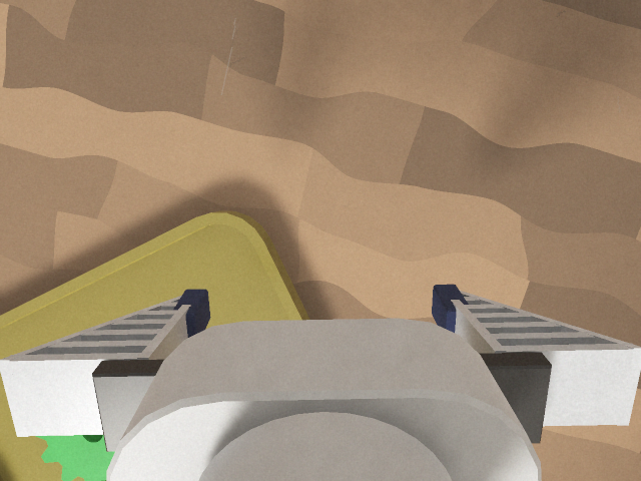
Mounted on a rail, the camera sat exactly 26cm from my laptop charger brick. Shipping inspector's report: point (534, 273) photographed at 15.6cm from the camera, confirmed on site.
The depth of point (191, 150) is 16.4cm.
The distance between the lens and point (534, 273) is 15.6cm.
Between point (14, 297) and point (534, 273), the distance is 18.2cm.
